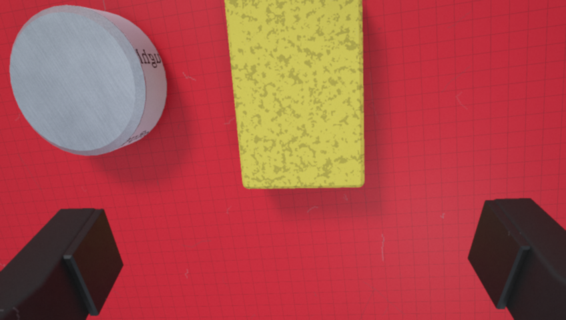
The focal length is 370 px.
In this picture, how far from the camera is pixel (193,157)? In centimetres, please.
24.8
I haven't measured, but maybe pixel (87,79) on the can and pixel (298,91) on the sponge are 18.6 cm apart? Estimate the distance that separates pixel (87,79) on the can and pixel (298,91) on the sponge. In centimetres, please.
11.9
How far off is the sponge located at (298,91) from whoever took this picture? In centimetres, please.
19.4
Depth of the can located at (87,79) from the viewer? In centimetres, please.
20.7
